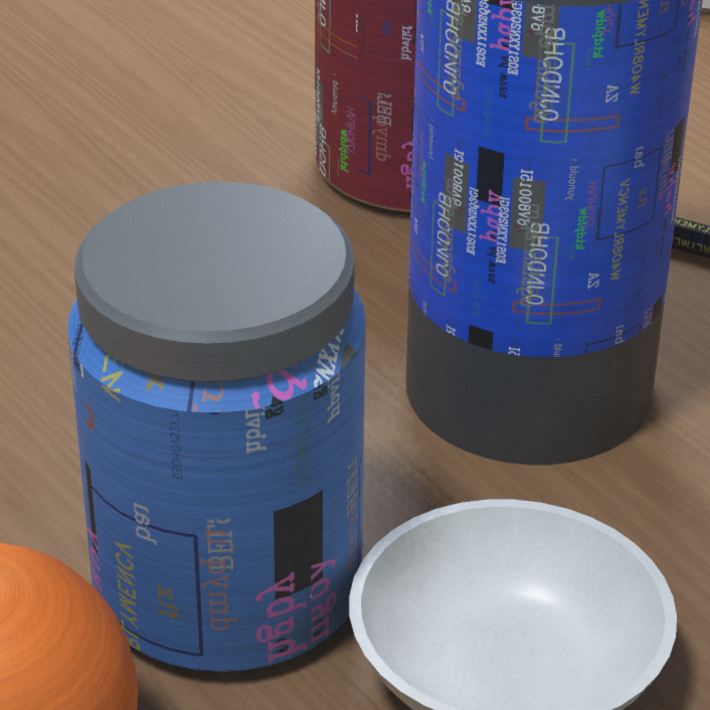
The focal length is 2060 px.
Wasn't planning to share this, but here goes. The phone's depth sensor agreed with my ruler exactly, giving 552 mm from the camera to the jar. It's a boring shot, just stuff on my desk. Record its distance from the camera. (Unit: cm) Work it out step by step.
Distance ≈ 55.2 cm (given)
There's nothing to calculate: the depth is 55.2 cm.
